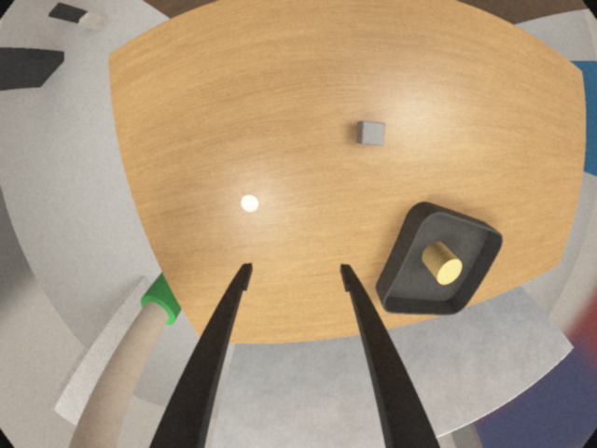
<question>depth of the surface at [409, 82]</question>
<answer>Seen from the camera, the surface at [409, 82] lies at a depth of 23.7 cm.</answer>
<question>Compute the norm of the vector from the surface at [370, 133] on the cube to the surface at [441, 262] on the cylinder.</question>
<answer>The vector from the surface at [370, 133] on the cube to the surface at [441, 262] on the cylinder has a length of 21.7 cm.</answer>
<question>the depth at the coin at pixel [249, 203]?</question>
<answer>The camera is separated from the coin at pixel [249, 203] by 31 cm.</answer>
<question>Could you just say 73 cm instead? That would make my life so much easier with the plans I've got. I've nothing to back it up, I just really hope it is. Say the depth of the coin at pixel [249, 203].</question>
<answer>Relative to the camera, the coin at pixel [249, 203] sits at a depth of 31 cm.</answer>
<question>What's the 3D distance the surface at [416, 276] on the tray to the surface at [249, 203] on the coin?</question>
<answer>As the crow flies, the surface at [416, 276] on the tray to the surface at [249, 203] on the coin is 31.4 cm.</answer>
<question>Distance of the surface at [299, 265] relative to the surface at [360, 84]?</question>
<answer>Measured point to point, the surface at [360, 84] and the surface at [299, 265] are 28 cm apart.</answer>
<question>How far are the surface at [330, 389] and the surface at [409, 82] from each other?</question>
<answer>The segment joining the surface at [330, 389] and the surface at [409, 82] has a length of 67.6 cm.</answer>
